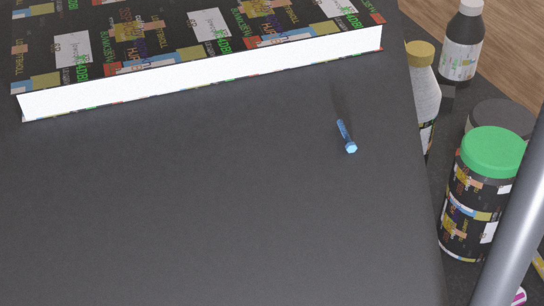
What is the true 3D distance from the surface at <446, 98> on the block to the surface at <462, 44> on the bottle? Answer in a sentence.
The direct distance between the surface at <446, 98> on the block and the surface at <462, 44> on the bottle works out to 76 mm.
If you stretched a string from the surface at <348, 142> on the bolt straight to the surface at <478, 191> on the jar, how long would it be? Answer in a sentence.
A string stretched from the surface at <348, 142> on the bolt to the surface at <478, 191> on the jar would measure 327 mm.
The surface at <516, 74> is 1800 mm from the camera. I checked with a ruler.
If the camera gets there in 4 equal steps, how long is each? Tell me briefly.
Going by the figure you gave, it's 450 mm.
